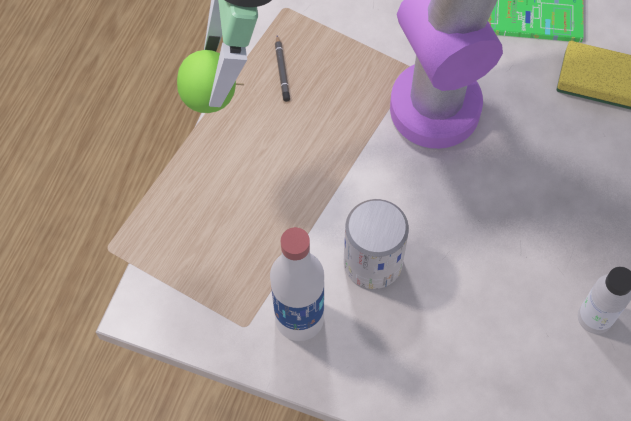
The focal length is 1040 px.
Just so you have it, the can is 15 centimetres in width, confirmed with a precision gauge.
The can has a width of 15 centimetres.
